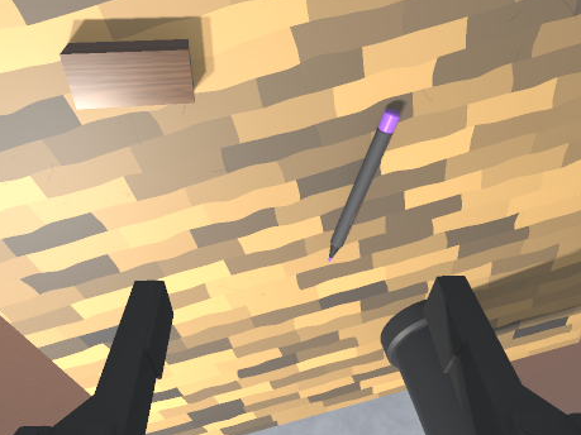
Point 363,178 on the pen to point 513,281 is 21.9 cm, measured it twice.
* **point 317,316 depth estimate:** 37.1 cm.
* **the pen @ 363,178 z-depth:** 27 cm.
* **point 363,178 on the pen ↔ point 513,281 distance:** 21.9 cm.
